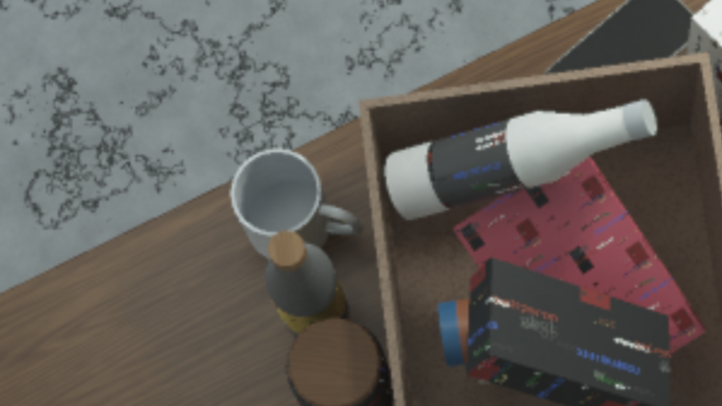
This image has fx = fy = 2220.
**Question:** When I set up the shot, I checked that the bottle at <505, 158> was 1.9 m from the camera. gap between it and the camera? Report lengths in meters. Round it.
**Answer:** 1.9 m.

